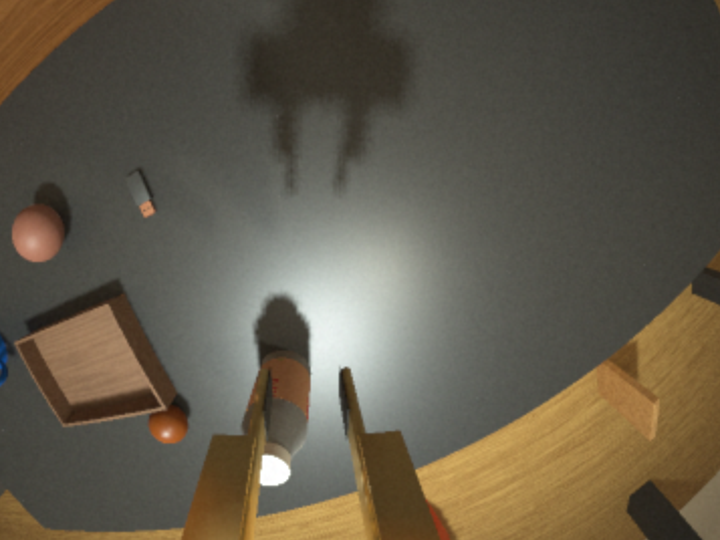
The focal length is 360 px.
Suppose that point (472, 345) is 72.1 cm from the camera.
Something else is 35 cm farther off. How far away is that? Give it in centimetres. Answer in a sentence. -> It works out to 107.1 cm.
